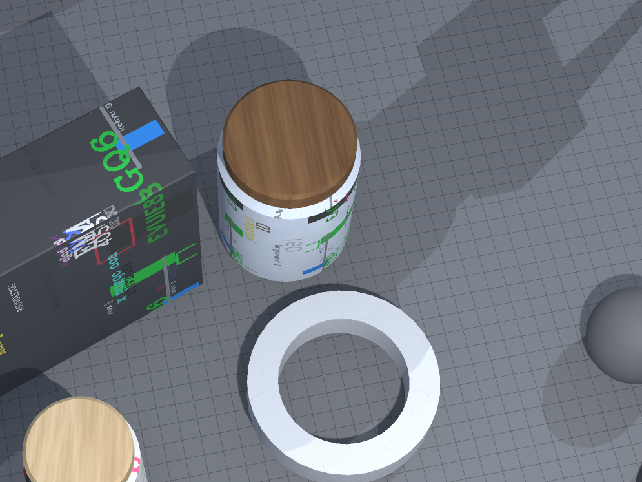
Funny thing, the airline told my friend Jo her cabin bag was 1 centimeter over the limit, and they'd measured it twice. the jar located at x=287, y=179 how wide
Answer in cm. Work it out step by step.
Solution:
Distance from the camera ~ 80.5 cm
Opposite edges: (217, 180), (357, 180)
Size in the image = 357 - 217 = 140 px
Focal length ~ 1450 px
Actual size = distance from the camera * size in the image / focal length = 80.5 * 140 / 1450 = 7.8 cm
